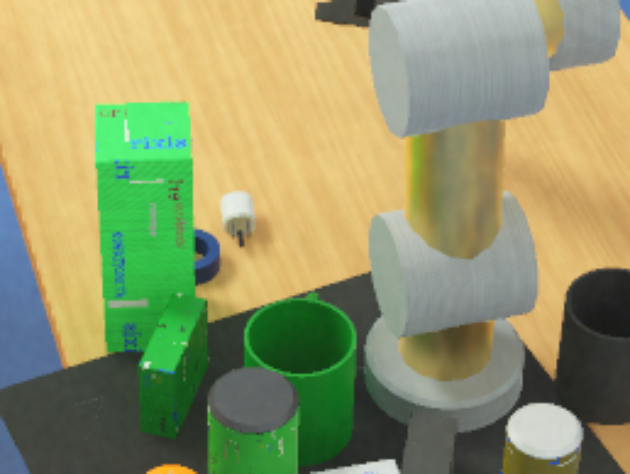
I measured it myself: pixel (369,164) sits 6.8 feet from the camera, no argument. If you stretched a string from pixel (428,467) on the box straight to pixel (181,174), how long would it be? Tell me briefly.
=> Straight line: 0.9 feet.
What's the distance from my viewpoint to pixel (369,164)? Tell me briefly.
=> From what you told me, 6.8 feet.
